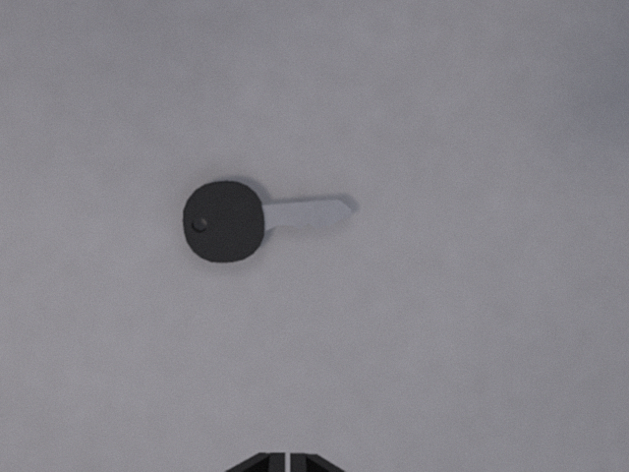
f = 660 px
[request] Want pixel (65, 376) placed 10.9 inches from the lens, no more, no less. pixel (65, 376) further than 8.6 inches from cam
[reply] No.
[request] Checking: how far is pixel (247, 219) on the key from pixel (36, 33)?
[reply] 2.7 inches.
